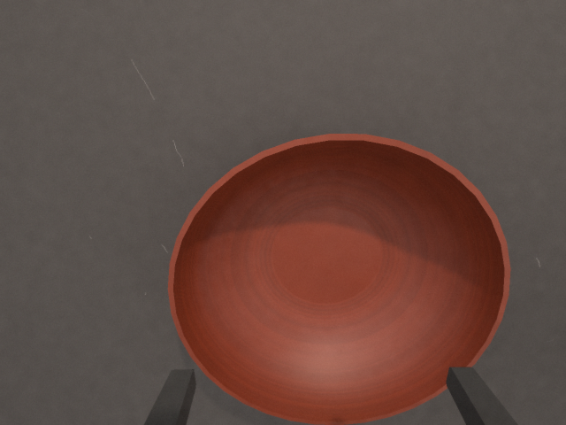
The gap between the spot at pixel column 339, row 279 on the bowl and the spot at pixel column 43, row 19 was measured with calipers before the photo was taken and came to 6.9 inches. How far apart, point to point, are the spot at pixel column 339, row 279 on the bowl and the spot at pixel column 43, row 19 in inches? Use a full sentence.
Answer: Measured in 3D, the distance from the spot at pixel column 339, row 279 on the bowl to the spot at pixel column 43, row 19 is 6.9 inches.
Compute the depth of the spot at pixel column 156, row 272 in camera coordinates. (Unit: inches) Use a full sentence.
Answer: The spot at pixel column 156, row 272 sits 7.1 inches from the camera.
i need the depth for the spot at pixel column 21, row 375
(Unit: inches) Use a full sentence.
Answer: Along the camera's viewing axis, the spot at pixel column 21, row 375 is 8.2 inches out.
